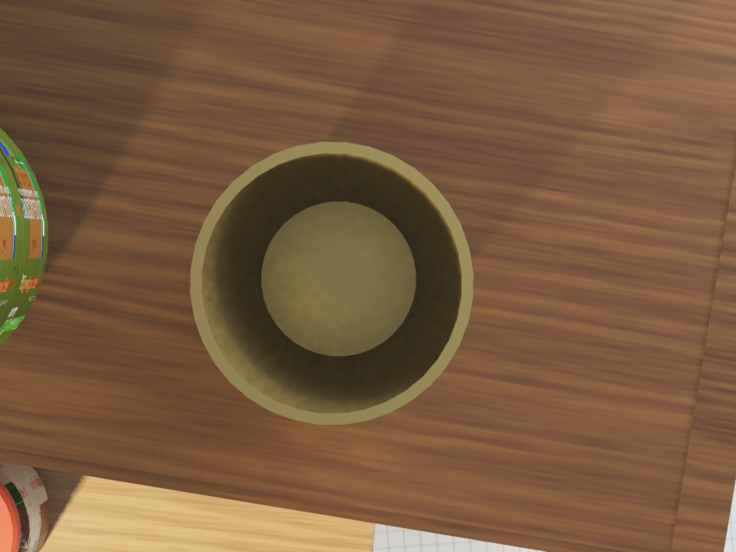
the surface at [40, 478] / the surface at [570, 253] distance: 0.611 m
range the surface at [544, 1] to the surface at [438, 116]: 0.046 m
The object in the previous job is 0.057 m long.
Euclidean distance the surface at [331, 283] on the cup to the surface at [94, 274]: 0.07 m
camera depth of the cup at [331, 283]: 0.786 m
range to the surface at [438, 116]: 0.789 m
